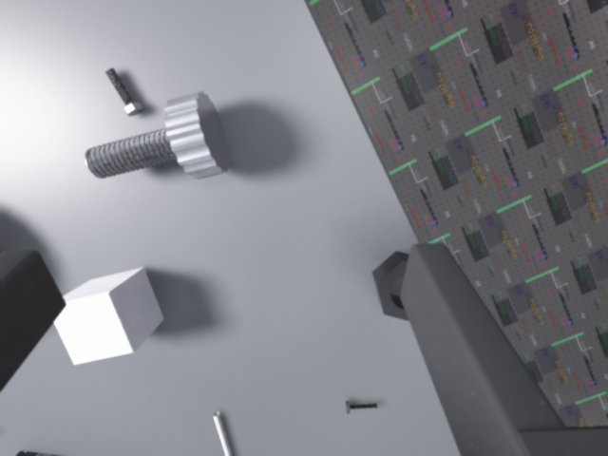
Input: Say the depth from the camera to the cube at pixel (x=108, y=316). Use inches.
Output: 6.6 inches
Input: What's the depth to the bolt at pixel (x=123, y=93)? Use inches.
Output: 6.7 inches
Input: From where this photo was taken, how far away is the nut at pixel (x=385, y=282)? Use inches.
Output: 6.9 inches
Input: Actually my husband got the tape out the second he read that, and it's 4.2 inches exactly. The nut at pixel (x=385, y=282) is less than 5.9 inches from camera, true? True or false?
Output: True
